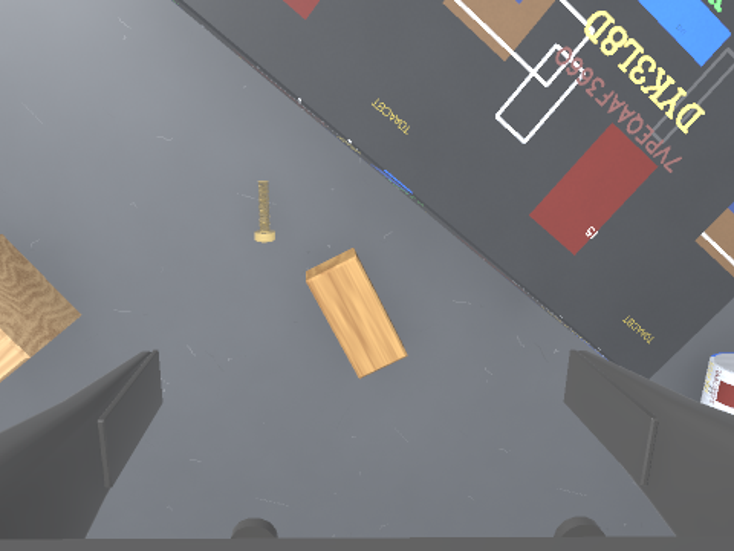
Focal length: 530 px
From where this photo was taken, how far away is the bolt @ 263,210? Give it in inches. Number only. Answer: 9.2
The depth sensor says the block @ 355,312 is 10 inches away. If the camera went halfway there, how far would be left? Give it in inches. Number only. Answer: 5
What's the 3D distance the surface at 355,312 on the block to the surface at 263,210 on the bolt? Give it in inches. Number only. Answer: 2.6
